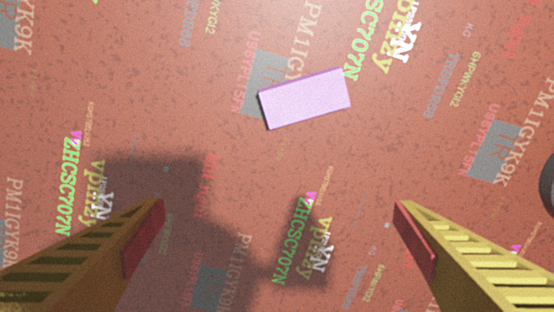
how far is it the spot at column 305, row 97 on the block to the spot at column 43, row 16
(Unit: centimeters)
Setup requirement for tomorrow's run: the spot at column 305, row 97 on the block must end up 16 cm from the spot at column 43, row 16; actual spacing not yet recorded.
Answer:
My estimate is 21.7cm.
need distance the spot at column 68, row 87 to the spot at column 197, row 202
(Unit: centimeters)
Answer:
Close to 14.8cm.
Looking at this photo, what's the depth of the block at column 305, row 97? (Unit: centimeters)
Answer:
Maybe 29.5cm.
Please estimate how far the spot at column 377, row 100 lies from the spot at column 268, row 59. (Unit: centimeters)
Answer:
Roughly 10.1cm.
